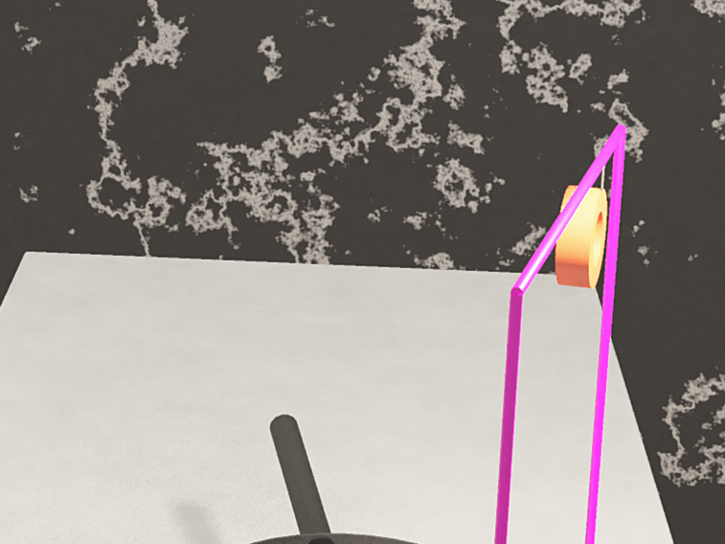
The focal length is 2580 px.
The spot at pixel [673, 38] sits 417 cm from the camera.
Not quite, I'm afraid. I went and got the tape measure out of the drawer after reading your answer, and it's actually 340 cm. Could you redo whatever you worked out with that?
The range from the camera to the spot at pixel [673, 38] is 340 cm.
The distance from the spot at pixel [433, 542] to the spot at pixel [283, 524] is 10 cm.
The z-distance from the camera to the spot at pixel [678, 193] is 345 cm.
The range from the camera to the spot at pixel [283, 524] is 174 cm.
